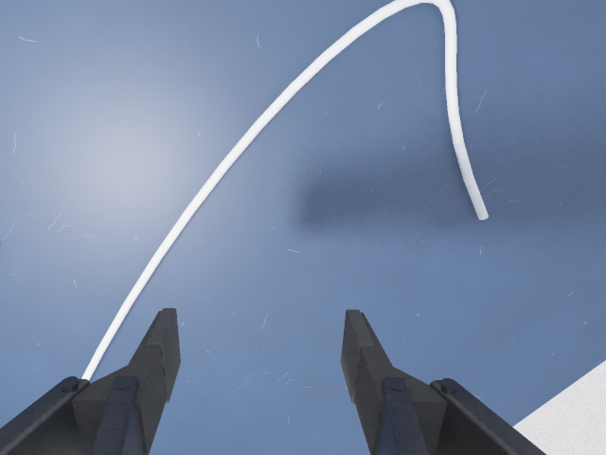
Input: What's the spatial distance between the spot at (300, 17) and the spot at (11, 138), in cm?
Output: I get 19.1 cm.
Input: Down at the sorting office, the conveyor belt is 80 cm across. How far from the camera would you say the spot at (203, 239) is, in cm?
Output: Maybe 25.3 cm.
